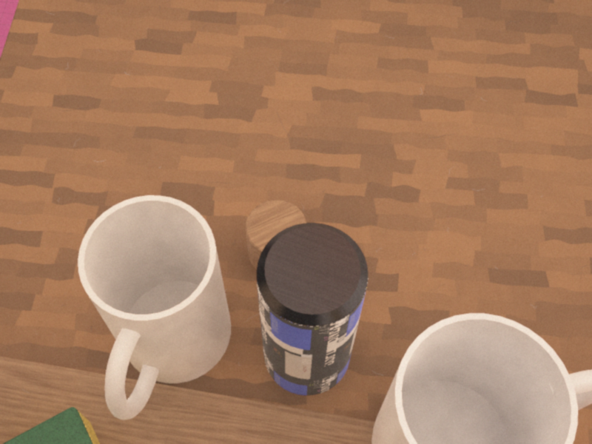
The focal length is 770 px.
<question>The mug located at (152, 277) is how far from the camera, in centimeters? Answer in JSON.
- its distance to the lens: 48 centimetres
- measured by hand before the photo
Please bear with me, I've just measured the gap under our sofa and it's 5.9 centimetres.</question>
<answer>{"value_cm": 48}</answer>
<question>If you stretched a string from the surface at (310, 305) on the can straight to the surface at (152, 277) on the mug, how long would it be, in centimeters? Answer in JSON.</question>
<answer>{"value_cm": 16.1}</answer>
